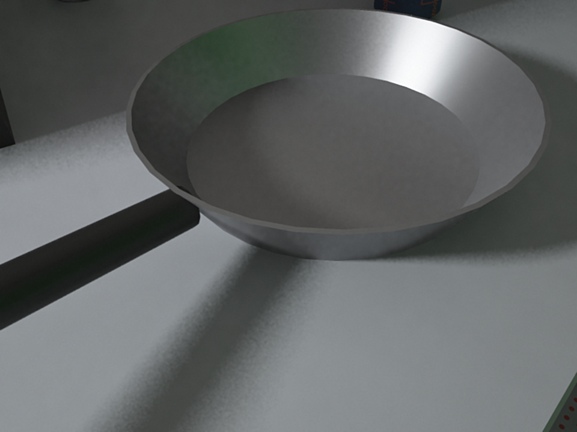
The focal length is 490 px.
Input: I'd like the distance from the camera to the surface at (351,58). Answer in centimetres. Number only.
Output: 38.2
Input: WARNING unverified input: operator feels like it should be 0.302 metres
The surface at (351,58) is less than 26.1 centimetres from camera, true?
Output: No.
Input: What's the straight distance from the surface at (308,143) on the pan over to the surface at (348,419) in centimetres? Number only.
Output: 18
